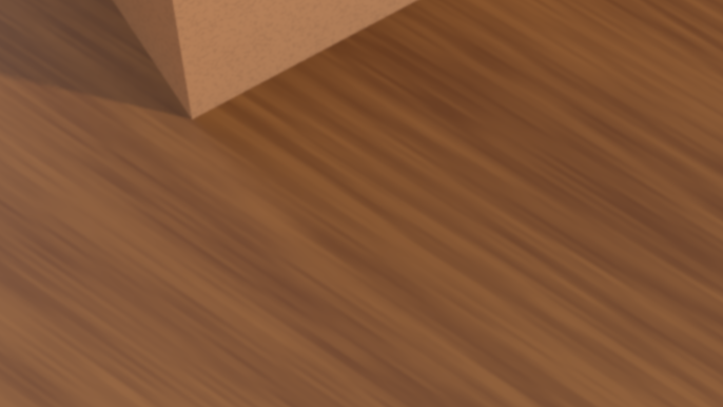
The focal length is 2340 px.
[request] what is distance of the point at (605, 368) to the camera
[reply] Somewhere near 64.4 centimetres.
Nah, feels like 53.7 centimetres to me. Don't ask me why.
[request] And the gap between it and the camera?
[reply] Maybe 64.4 centimetres.
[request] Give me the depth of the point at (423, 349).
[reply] 64.7 centimetres.
